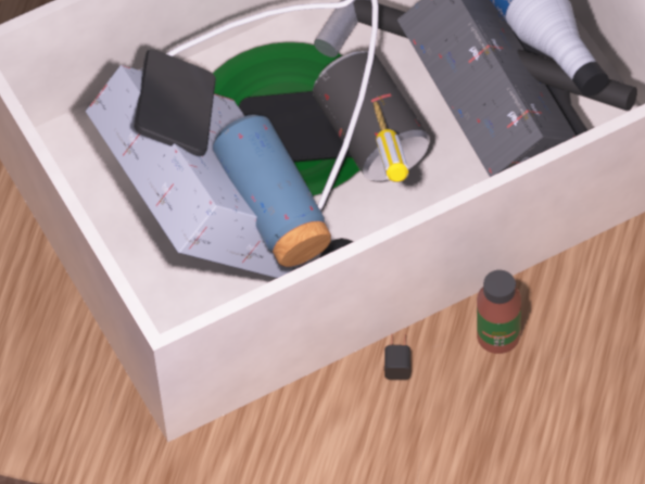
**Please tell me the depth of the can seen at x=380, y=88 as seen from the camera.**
10.2 feet

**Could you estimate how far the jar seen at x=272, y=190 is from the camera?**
9.8 feet

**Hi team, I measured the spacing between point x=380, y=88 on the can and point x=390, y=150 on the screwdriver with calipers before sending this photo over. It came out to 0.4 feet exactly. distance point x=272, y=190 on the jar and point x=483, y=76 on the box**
0.8 feet

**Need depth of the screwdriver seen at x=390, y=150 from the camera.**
9.5 feet

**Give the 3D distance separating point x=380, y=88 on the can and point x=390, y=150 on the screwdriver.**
0.4 feet

